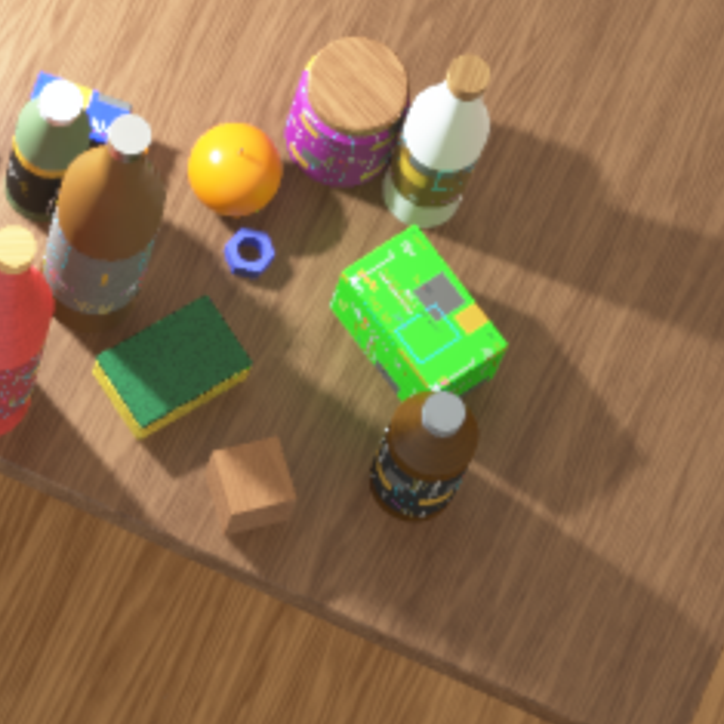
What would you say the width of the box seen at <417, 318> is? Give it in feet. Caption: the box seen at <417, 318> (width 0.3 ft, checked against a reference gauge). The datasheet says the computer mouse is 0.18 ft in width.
0.3 ft
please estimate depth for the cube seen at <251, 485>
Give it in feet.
15 ft
